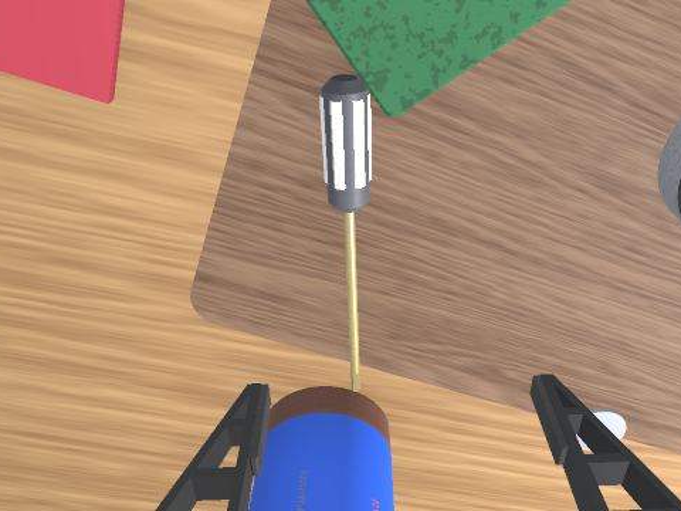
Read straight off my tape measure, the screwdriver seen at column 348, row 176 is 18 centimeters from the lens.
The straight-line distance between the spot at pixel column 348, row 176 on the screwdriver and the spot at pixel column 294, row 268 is 5 centimeters.
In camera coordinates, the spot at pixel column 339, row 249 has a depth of 21.1 centimeters.
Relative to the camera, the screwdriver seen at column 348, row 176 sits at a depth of 18 centimeters.
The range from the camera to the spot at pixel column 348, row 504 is 20.2 centimeters.
